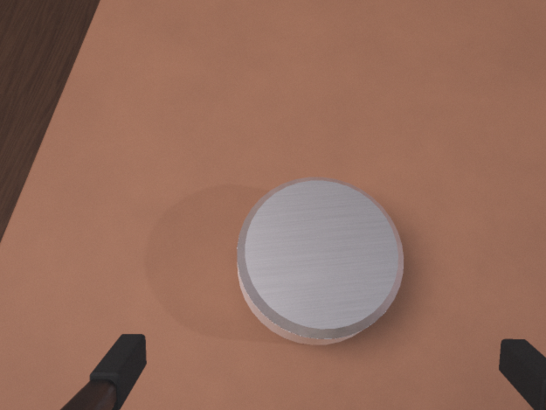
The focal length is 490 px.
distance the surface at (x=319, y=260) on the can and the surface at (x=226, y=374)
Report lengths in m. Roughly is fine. About 0.08 metres
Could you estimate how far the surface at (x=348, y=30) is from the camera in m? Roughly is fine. About 0.34 metres
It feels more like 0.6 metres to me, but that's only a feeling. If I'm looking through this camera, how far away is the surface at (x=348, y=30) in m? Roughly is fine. About 0.34 metres
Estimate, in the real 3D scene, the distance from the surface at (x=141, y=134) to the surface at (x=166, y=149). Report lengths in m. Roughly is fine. About 0.02 metres
